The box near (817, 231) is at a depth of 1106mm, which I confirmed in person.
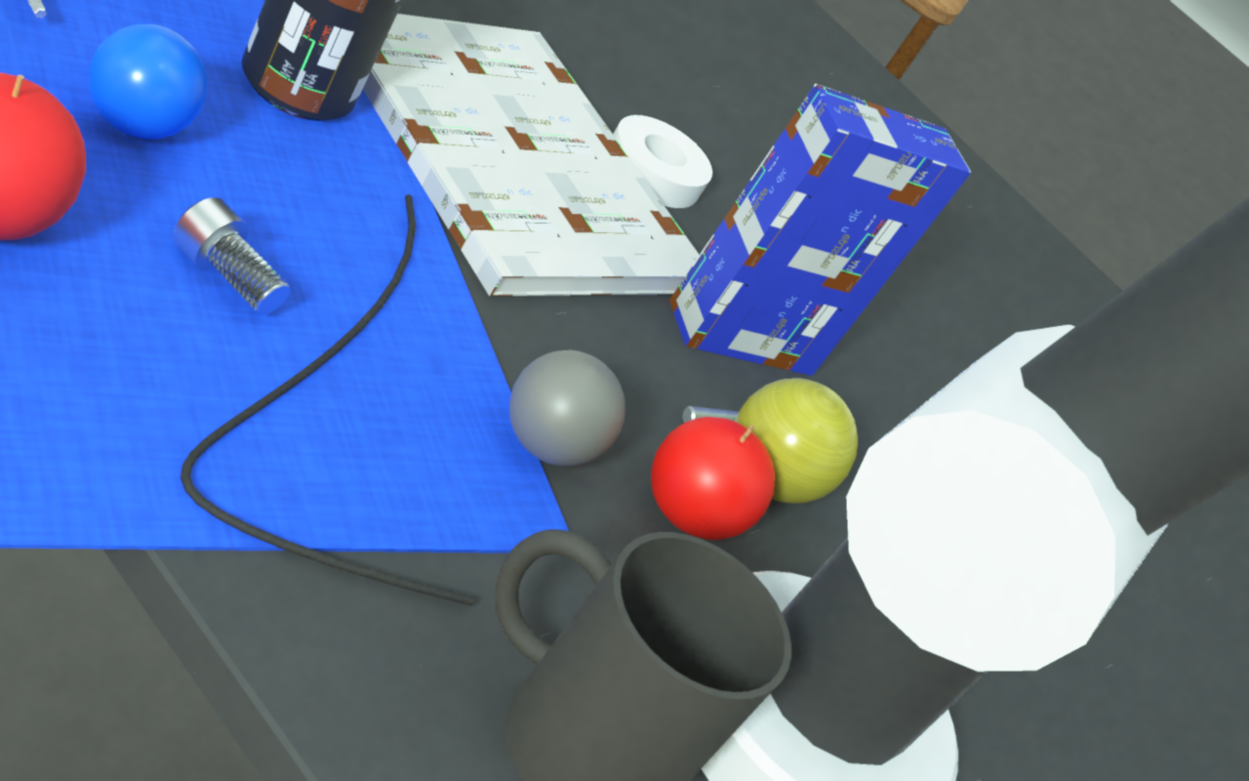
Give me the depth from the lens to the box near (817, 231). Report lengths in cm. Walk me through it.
Distance ≈ 110.6 cm (given)
So the depth is 110.6 cm.
